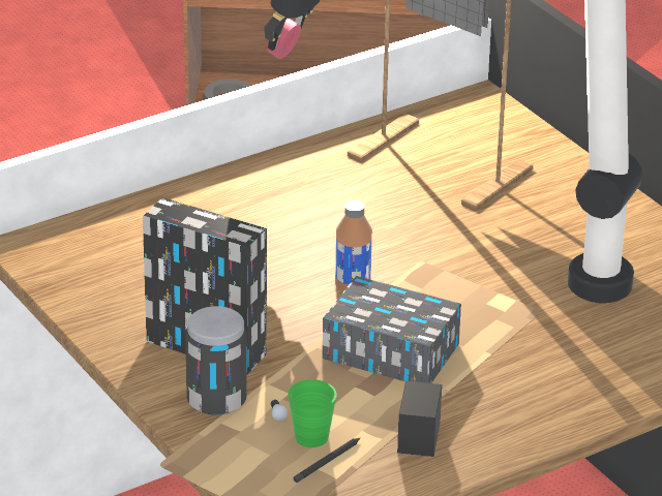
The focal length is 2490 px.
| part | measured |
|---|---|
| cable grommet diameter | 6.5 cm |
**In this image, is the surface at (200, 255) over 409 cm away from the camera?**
no

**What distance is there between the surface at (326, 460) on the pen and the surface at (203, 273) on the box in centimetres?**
33 cm

